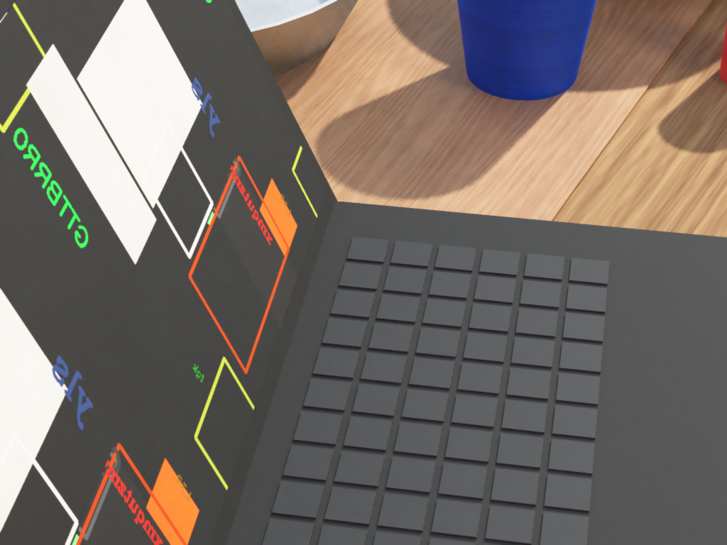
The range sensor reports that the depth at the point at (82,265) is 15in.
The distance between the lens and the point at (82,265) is 15in.
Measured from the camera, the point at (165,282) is 16.4in away.
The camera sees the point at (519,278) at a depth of 19.8in.
